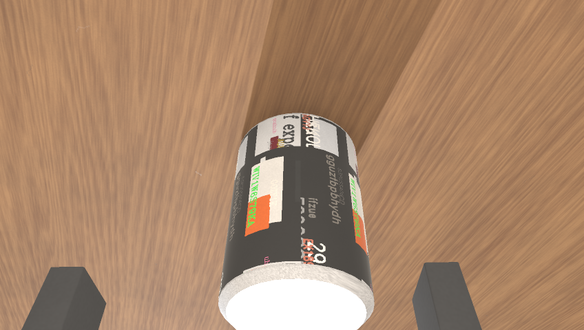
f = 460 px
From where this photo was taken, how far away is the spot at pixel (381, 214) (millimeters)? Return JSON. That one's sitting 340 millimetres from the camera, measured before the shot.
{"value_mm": 340}

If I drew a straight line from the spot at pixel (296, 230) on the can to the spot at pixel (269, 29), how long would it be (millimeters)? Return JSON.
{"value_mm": 103}

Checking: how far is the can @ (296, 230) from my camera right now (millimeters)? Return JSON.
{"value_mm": 209}

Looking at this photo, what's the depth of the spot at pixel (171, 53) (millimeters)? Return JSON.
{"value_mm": 246}

